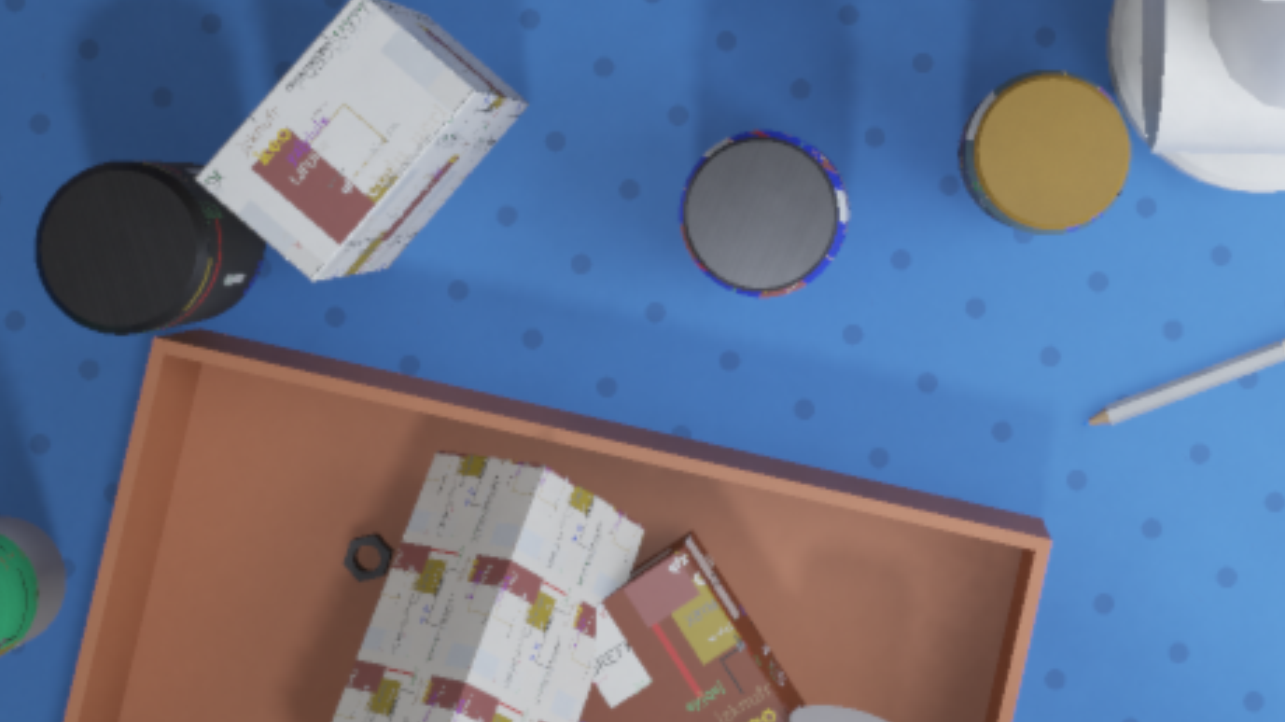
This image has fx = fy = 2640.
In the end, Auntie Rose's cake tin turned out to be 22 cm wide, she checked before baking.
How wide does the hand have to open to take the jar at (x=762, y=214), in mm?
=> 69 millimetres
